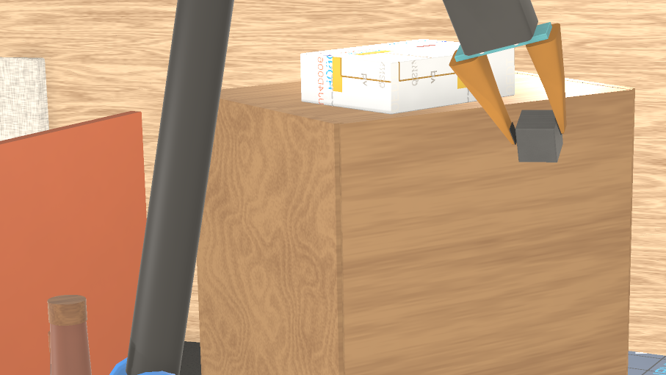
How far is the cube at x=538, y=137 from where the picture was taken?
154 cm
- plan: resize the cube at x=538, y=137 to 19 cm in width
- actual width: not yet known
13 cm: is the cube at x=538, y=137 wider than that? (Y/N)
N
